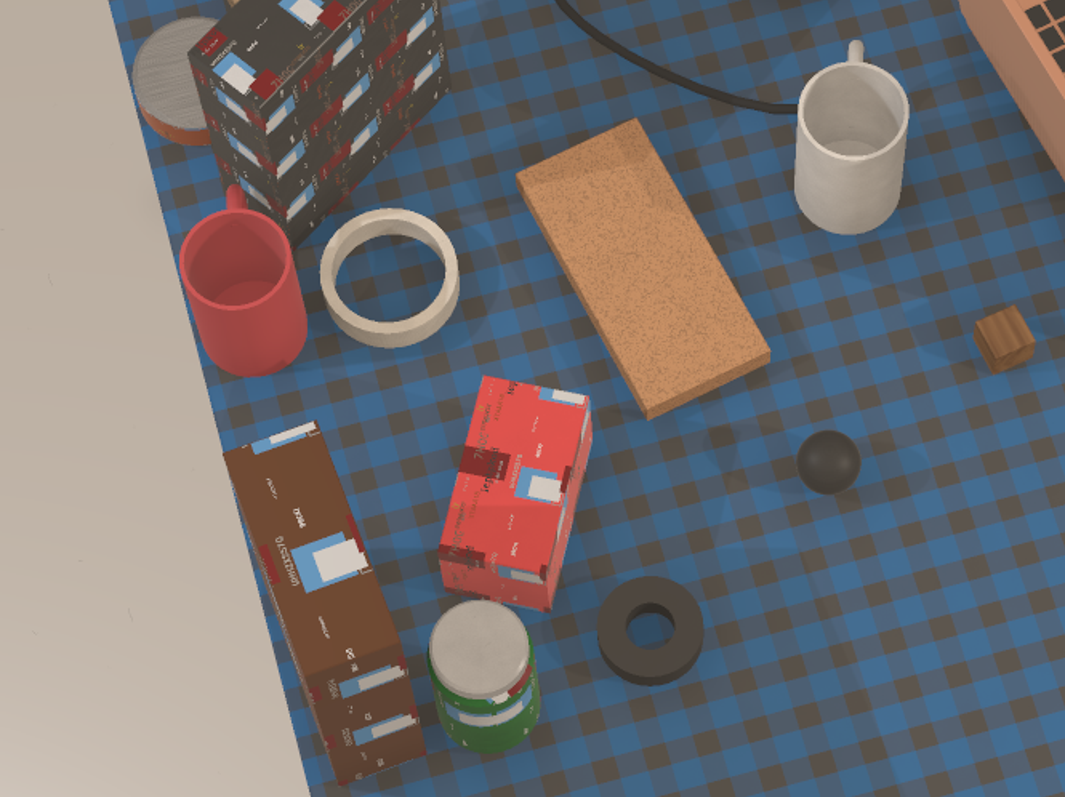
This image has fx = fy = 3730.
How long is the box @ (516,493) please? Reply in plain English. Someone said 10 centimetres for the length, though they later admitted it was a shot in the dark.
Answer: I'd say 14 centimetres.
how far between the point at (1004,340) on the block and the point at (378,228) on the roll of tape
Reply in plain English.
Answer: The distance is about 43 centimetres.
